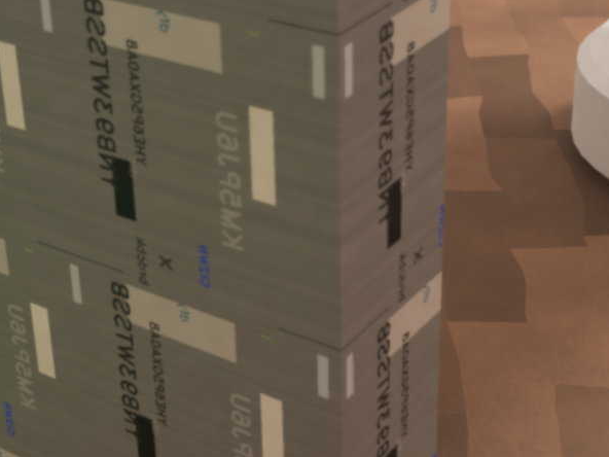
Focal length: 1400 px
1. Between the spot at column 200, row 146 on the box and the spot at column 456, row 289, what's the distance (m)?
0.195 m.
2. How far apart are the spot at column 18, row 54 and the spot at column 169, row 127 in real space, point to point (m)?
0.035 m.
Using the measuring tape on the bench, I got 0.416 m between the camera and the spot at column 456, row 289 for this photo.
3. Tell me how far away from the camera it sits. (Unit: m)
0.416 m.
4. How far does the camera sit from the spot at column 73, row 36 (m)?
0.24 m.
